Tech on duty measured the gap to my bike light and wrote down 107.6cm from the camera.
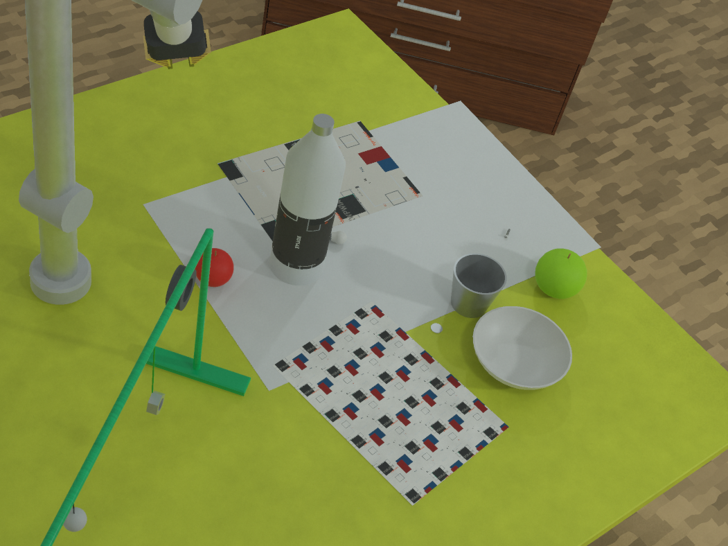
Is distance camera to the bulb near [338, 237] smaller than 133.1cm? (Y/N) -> N
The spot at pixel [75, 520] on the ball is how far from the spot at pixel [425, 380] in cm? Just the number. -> 66.8
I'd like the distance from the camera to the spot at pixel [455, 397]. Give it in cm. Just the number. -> 166.6
